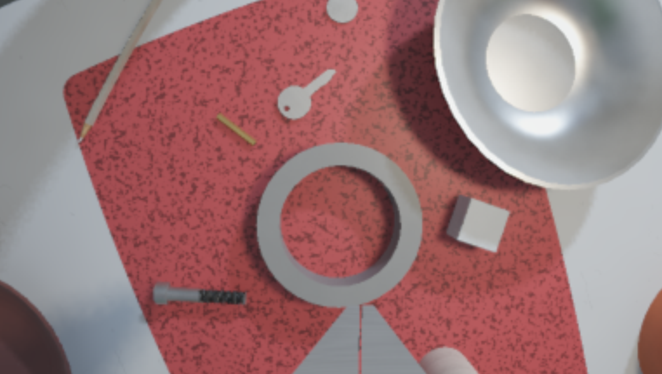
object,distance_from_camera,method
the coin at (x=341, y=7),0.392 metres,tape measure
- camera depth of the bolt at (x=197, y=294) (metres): 0.389
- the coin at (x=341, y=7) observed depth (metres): 0.392
